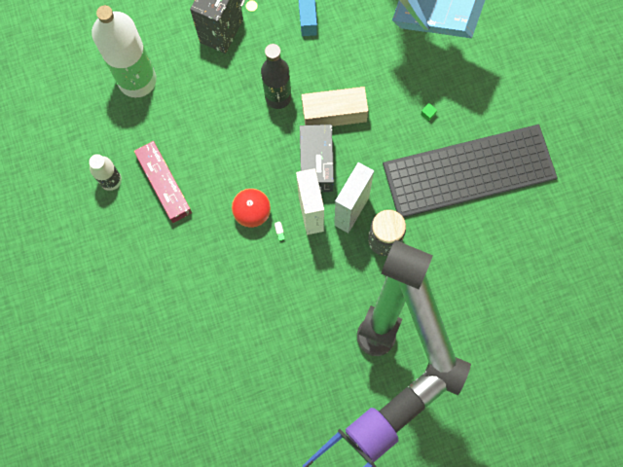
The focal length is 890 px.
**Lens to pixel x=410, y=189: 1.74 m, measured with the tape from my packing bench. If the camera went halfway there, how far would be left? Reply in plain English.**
That comes to 0.87 m.

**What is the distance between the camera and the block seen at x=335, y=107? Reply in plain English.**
The camera is 1.74 m from the block seen at x=335, y=107.

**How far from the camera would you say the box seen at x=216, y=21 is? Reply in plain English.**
The depth is 1.7 m.

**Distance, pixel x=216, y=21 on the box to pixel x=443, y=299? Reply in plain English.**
It comes to 0.69 m.

